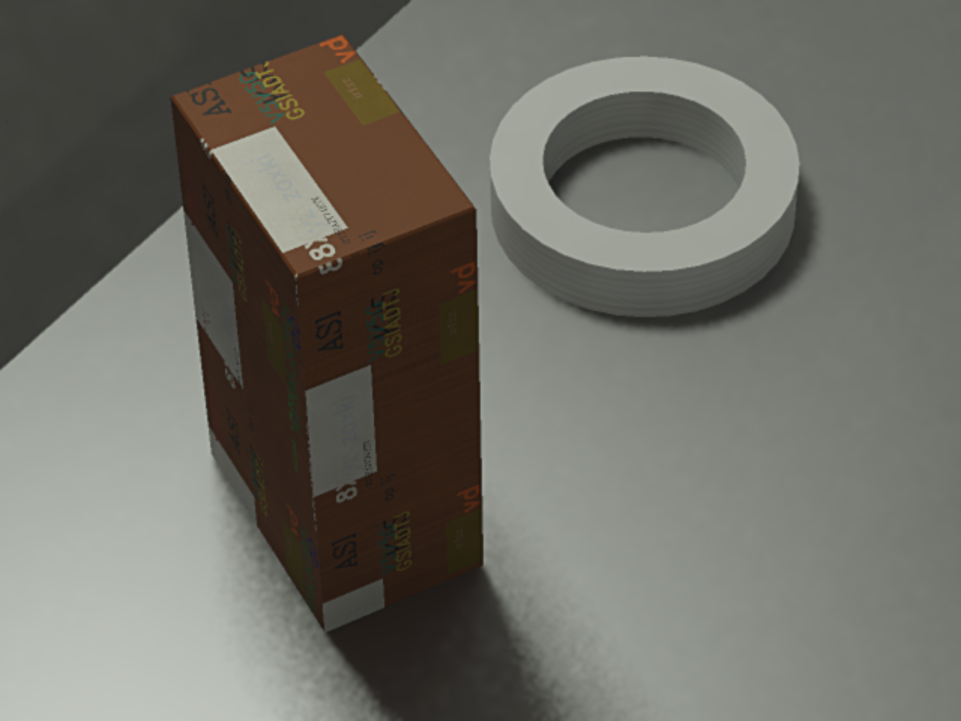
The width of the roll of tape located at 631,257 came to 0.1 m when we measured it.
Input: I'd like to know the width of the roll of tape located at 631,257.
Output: 0.1 m.
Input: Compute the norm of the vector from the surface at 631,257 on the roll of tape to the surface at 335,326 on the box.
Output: About 0.189 m.
